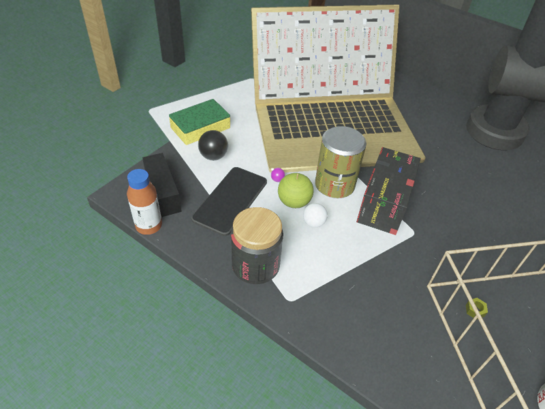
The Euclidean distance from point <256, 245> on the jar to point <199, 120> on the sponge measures 37.2 centimeters.
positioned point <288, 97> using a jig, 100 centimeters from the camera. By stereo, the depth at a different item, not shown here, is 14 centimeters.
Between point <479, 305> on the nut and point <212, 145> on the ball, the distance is 51.3 centimeters.
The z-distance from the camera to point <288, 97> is 100 centimeters.
